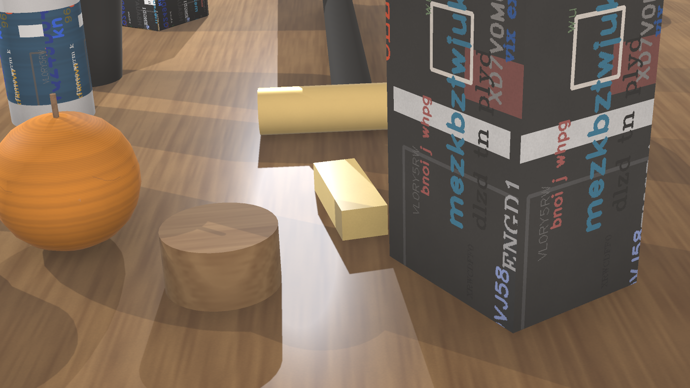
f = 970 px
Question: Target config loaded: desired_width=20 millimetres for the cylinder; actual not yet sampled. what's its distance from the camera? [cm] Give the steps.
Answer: True size ≈ 4.6 cm
Edge pixels: (162, 264), (279, 250)
Size in pixels = √((279 - 162)² + (264 - 250)²) = 118 px
Distance = focal length · true size / size in pixels = 970 · 4.6 / 118 = 37.8 cm
